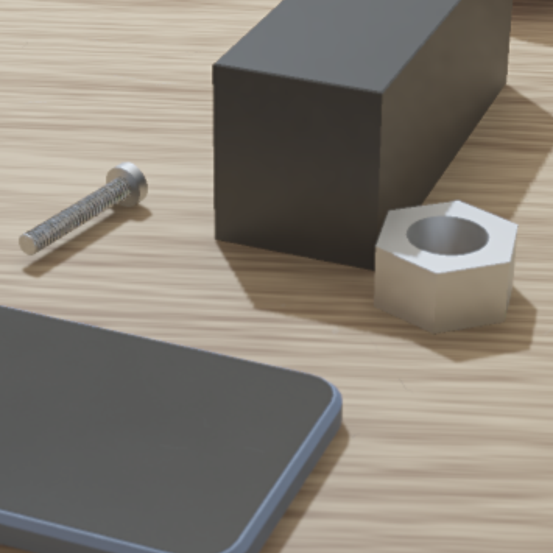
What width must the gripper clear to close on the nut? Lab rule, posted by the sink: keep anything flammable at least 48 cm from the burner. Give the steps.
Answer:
Depth ≈ 42.8 cm
Edge pixels: (375, 264), (513, 270)
Size in the image = √((513 - 375)² + (270 - 264)²) = 138 px
Focal length ≈ 1800 px
Actual size = depth · size in the image / focal length = 42.8 · 138 / 1800 = 3.3 cm
